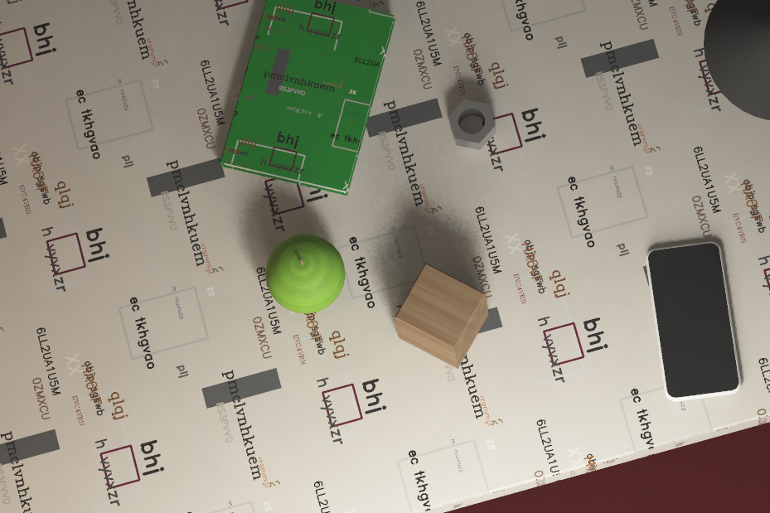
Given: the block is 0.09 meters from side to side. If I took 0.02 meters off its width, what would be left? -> 0.07 meters
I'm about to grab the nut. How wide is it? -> ~0.05 meters
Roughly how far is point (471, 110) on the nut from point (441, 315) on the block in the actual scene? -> ~0.26 meters
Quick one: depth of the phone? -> ~3.84 meters
